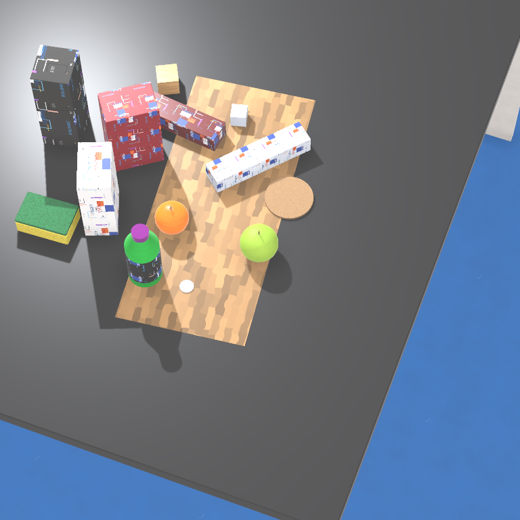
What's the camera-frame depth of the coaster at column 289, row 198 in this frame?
about 2.89 metres

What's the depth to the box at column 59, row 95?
about 2.8 metres

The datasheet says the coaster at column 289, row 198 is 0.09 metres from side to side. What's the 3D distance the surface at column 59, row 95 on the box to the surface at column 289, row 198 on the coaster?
about 0.46 metres

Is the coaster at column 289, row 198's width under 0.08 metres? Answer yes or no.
no

